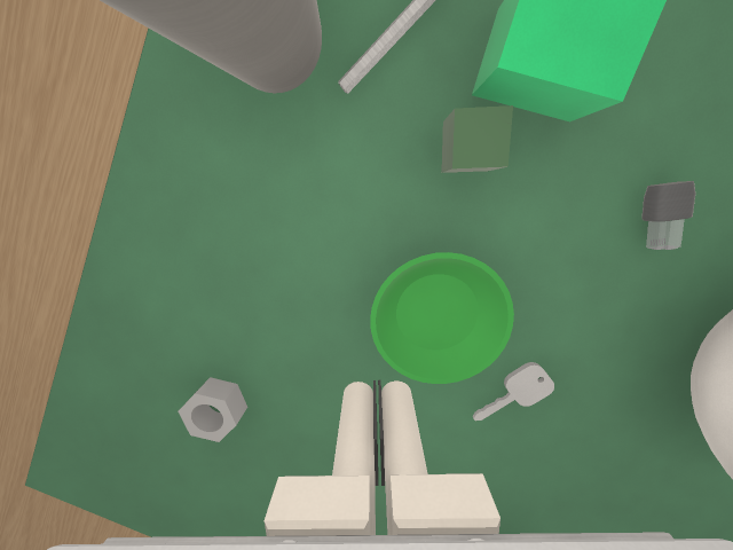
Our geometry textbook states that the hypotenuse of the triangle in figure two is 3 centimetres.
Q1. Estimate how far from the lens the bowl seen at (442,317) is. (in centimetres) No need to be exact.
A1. About 18 centimetres.

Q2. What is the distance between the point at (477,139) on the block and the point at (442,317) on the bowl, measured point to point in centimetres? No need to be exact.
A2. About 10 centimetres.

